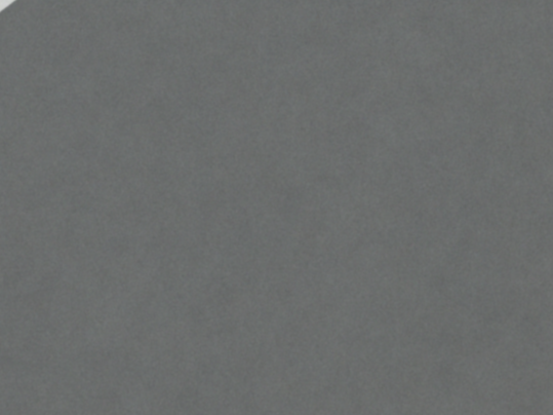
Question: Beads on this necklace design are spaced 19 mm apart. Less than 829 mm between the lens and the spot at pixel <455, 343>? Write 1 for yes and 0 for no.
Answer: 1

